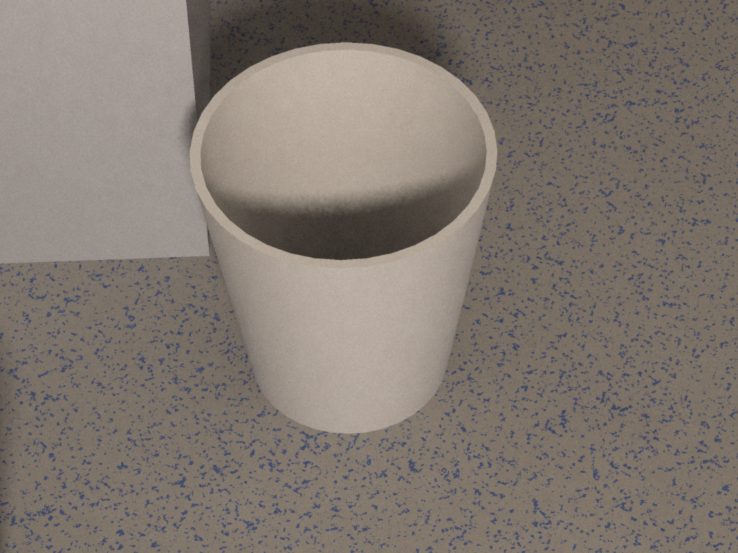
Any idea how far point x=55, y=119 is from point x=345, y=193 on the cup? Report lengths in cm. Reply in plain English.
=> I'd say 9 cm.
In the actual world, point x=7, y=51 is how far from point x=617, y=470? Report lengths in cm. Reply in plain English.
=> Looks like 21.8 cm.
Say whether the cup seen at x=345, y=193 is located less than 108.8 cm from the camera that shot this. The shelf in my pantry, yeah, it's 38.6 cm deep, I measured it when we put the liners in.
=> Yes.
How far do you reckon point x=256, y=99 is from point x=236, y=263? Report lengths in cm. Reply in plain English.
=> The distance is about 5.7 cm.
